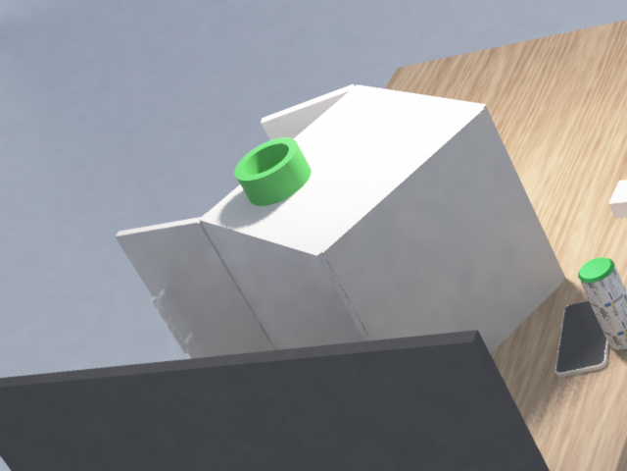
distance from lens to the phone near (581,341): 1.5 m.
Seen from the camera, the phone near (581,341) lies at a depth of 1.5 m.
